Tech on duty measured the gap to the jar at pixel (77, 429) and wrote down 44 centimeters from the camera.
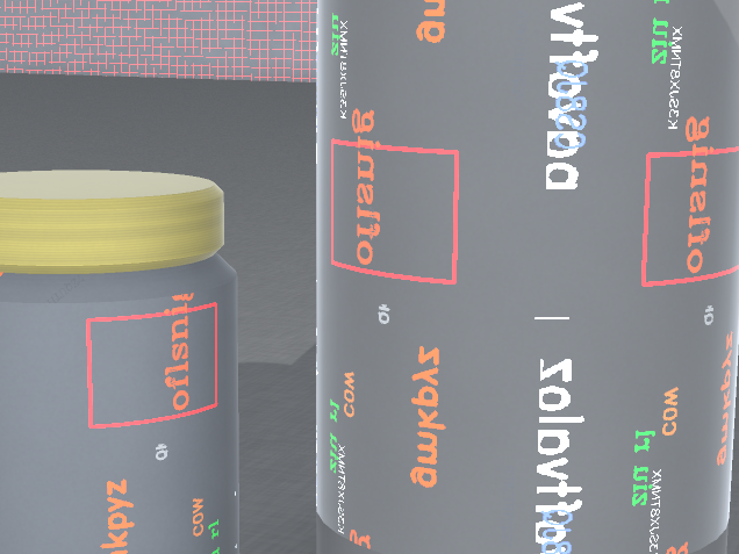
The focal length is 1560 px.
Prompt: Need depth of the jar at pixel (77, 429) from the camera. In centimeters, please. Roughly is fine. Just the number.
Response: 44

